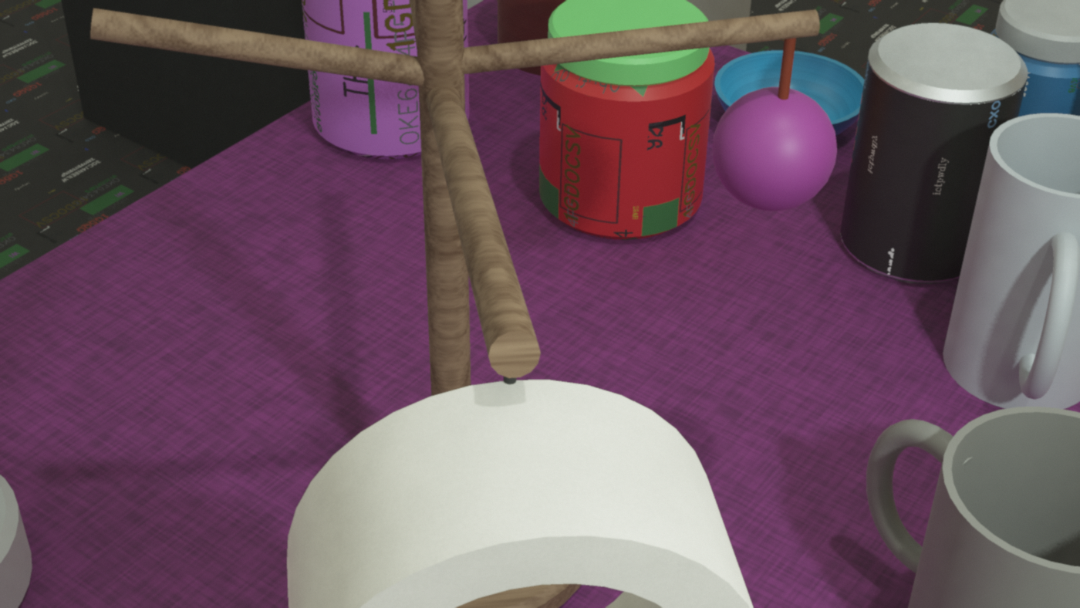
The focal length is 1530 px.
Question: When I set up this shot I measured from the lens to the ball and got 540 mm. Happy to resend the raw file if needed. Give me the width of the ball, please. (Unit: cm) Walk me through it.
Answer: Distance from the camera = 54.0 cm (your figure)
Endpoints: (730, 192), (818, 105)
Apparent size = √((818 − 730)² + (192 − 105)²) = 124 px
True size = distance from the camera × apparent size ÷ focal length = 54.0 × 124 ÷ 1530 = 4.4 cm
